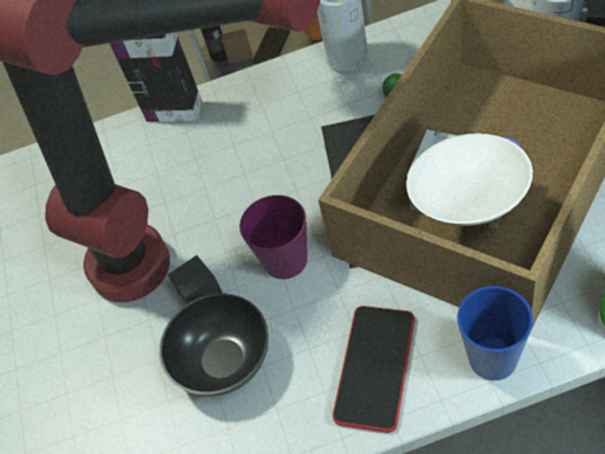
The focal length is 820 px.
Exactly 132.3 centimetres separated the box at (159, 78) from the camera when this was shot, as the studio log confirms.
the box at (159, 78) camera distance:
132.3 centimetres
